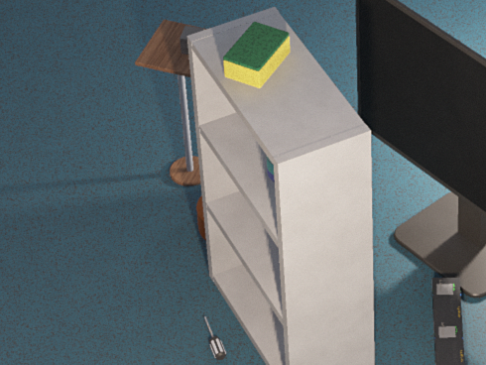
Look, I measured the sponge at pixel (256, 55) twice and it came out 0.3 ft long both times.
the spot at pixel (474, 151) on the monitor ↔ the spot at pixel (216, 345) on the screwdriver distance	1.5 ft.
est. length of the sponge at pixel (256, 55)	0.3 ft.
